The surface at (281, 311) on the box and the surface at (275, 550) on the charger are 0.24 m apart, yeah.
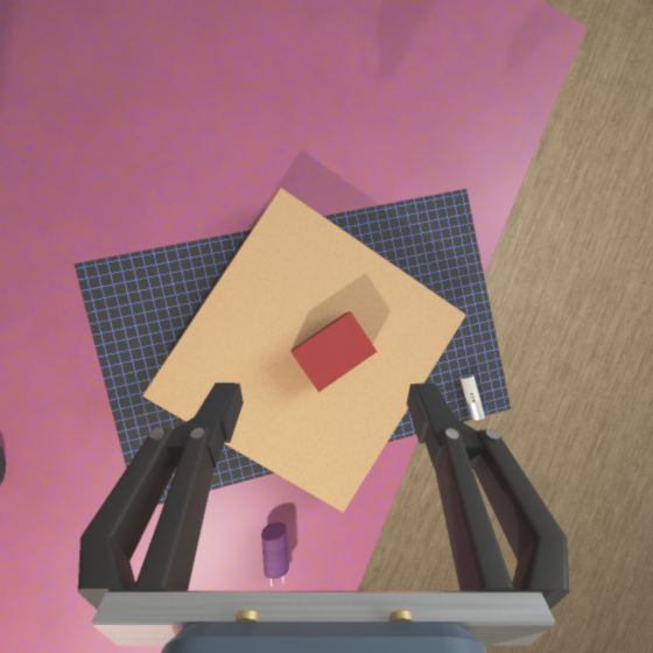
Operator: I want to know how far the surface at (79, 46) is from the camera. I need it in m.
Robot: 0.292 m.
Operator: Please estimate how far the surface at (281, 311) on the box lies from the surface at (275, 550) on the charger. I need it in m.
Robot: 0.24 m.
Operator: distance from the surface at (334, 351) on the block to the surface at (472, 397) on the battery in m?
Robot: 0.18 m.
